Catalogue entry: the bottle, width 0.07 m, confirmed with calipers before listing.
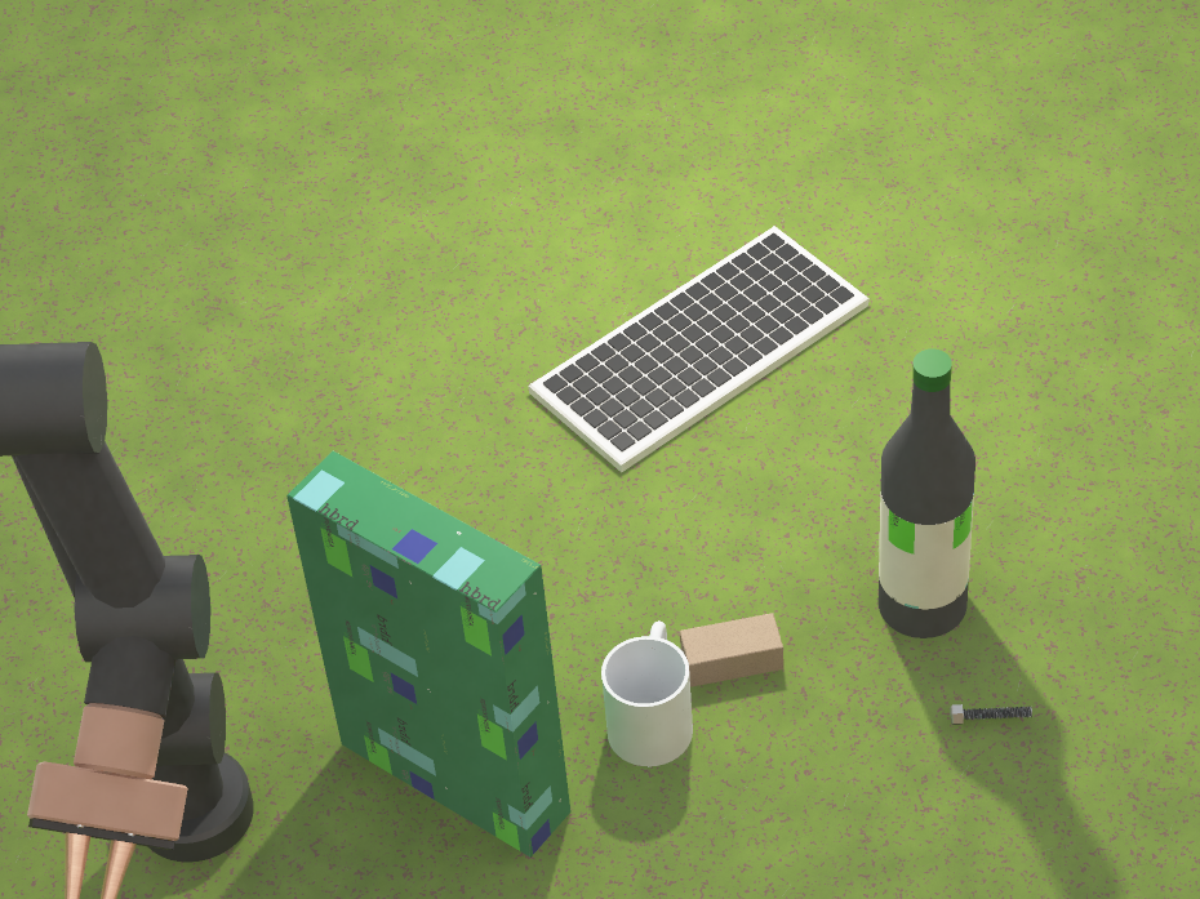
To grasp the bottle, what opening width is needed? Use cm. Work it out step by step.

Actual size ~ 7.0 cm (as stated)
Answer: 7.0 cm
